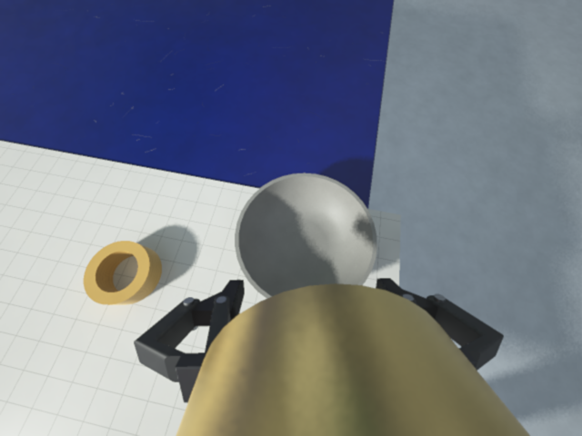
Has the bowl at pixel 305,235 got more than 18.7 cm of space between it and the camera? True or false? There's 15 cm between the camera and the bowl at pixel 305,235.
false

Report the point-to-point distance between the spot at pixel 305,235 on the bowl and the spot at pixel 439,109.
94.1 cm

